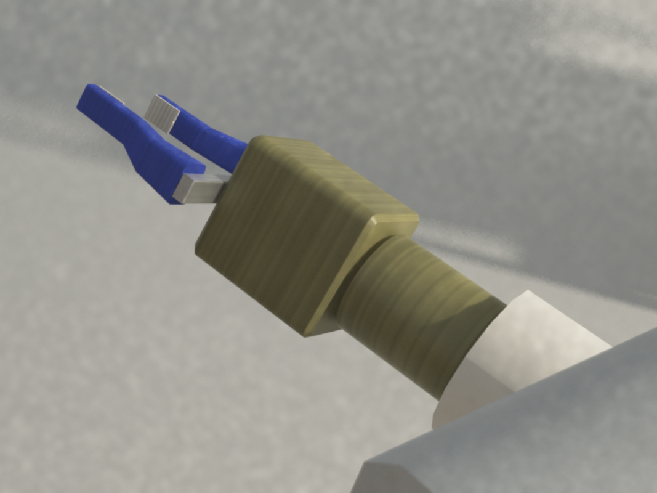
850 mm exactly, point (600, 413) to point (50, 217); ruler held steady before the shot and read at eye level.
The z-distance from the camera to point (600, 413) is 222 mm.
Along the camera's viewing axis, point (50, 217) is 1010 mm out.
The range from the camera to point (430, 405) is 871 mm.
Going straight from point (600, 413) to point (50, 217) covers 850 mm.
